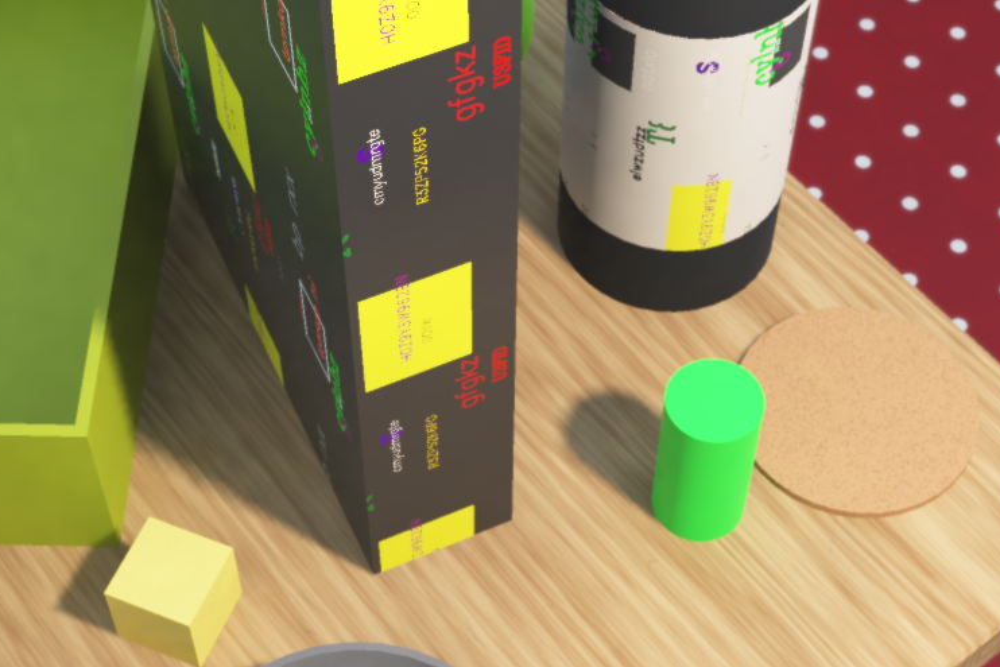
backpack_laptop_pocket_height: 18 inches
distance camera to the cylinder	27.5 inches
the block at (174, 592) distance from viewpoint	27.5 inches
